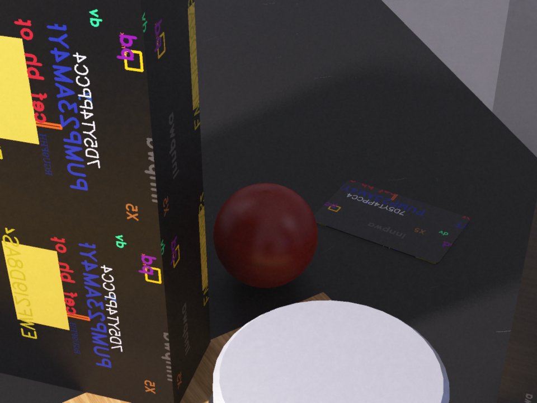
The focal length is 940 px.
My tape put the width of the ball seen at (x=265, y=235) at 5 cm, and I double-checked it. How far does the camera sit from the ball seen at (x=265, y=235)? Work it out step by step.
Physical size: about 5.0 cm (your figure)
Endpoints: (213, 235), (317, 235)
Size in pixels = 317 - 213 = 104 px
Depth = focal length * physical size / size in pixels = 940 * 5.0 / 104 = 45.2 cm
